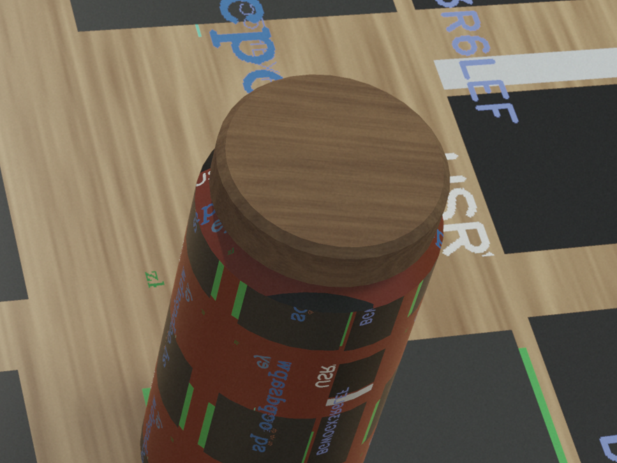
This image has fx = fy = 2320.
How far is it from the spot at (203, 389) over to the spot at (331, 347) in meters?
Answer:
Approximately 0.045 m
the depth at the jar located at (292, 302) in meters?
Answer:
Approximately 0.553 m
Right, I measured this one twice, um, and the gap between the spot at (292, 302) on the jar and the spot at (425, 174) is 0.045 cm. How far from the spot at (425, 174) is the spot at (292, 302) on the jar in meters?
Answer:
That 0.045 cm doesn't fit this picture. I'd estimate 0.045 m.
